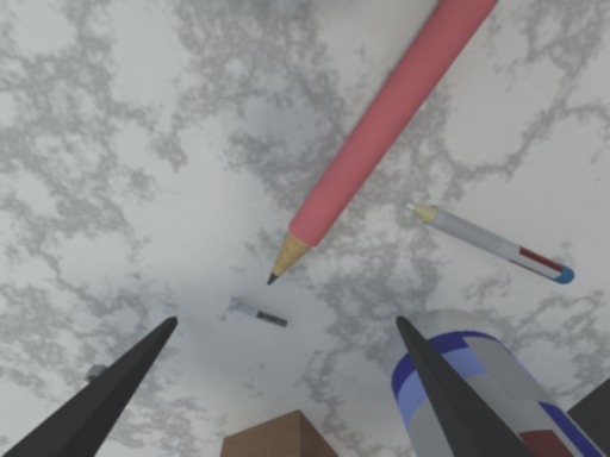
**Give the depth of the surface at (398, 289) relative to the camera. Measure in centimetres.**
I'd estimate 12.8cm.

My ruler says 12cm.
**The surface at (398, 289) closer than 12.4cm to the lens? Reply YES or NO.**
YES

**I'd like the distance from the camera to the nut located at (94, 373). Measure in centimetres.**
Depth: 12.6cm.

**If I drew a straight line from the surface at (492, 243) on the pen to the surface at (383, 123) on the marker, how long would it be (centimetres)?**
Straight line: 6.7cm.

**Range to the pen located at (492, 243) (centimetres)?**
Depth: 10.3cm.

